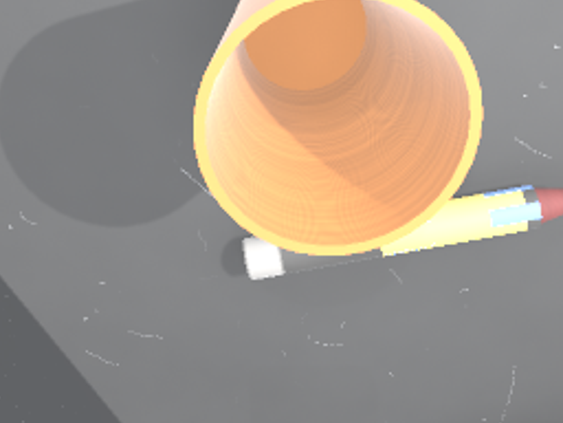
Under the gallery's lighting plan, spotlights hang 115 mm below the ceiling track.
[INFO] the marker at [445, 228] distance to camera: 318 mm
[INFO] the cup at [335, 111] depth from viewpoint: 284 mm
